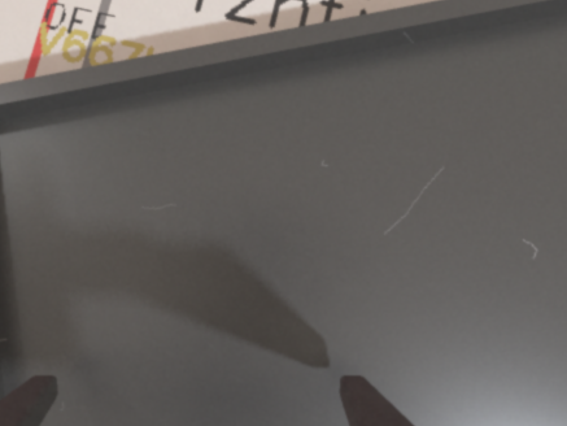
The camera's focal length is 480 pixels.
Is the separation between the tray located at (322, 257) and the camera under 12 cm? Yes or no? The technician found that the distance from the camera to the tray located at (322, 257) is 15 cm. No
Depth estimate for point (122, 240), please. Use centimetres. The depth of point (122, 240) is 15 cm.
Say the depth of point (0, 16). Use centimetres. The camera sees point (0, 16) at a depth of 16 cm.
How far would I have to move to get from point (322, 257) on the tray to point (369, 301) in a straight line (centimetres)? Point (322, 257) on the tray and point (369, 301) are 2 cm apart.
